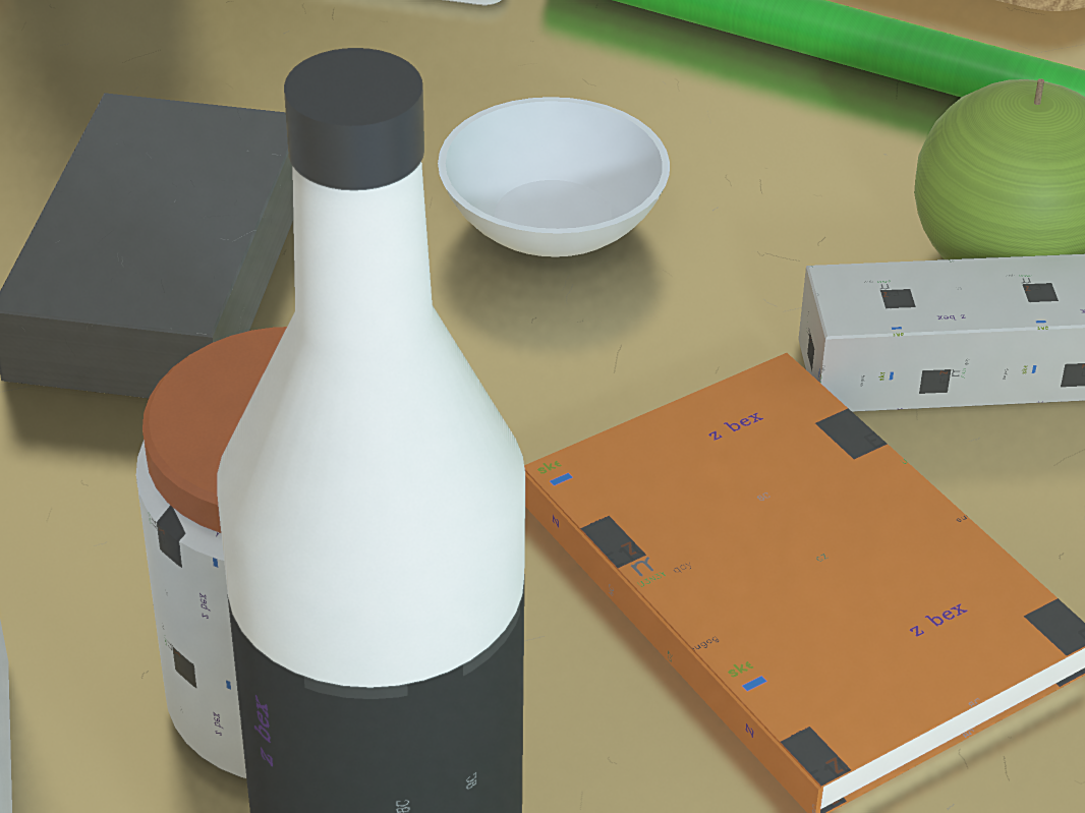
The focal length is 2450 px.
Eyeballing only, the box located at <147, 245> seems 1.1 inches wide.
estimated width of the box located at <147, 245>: 3.7 inches
